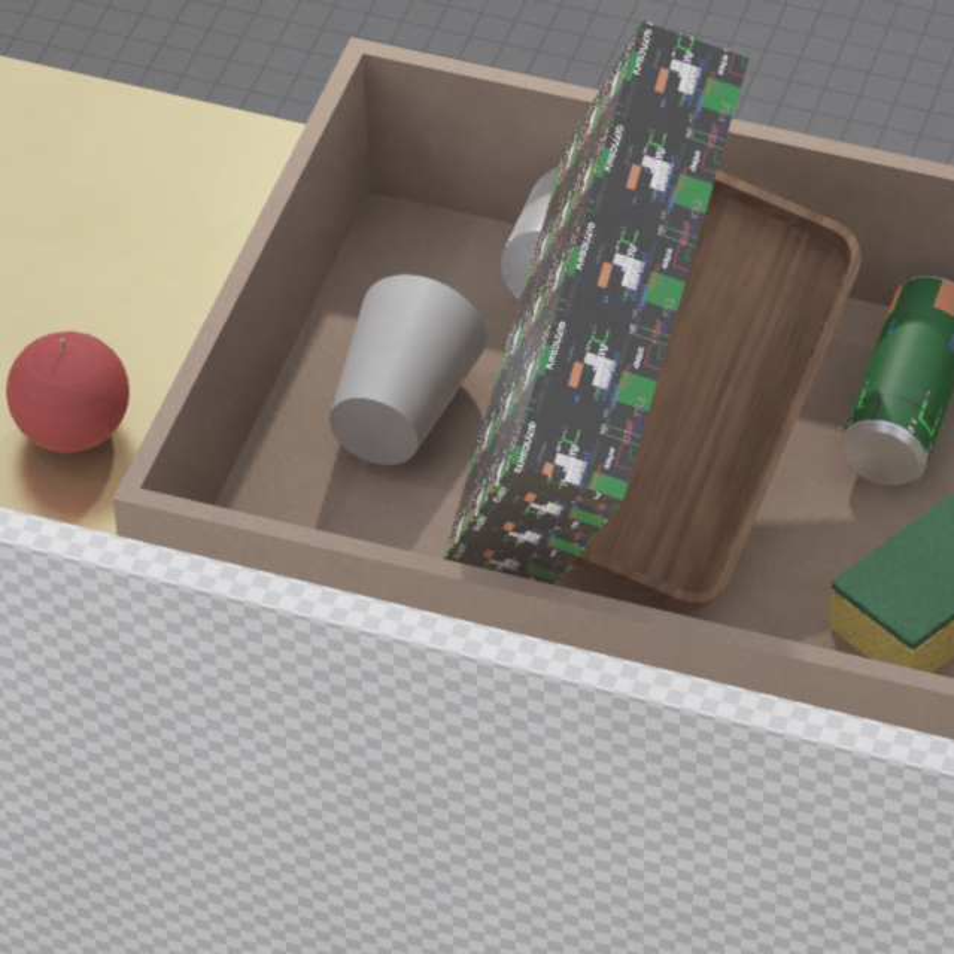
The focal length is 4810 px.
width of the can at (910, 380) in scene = 0.05 m.
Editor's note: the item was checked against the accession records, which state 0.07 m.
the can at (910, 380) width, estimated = 0.07 m.
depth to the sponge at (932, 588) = 3.69 m.
